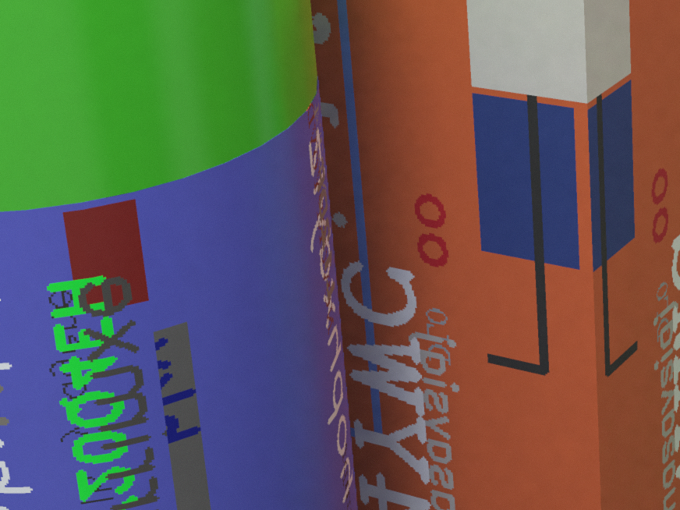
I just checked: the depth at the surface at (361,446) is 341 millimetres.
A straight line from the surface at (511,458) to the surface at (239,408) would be 67 millimetres long.
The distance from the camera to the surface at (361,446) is 341 millimetres.
